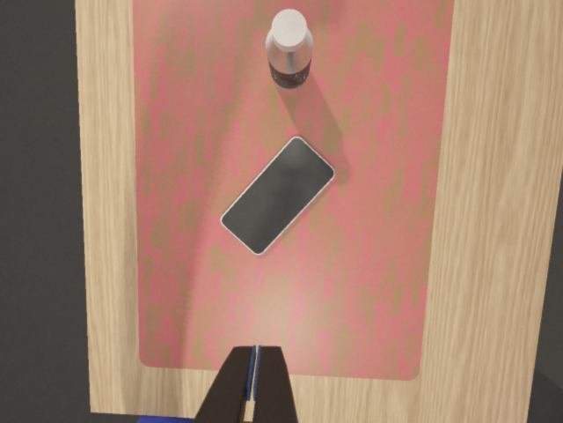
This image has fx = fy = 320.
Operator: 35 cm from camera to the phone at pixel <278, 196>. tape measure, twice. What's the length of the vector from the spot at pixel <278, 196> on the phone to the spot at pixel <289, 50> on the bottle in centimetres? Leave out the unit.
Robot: 14.9
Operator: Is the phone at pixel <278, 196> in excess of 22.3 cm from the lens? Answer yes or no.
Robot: yes
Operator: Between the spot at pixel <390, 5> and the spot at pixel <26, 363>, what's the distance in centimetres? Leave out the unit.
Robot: 139.9
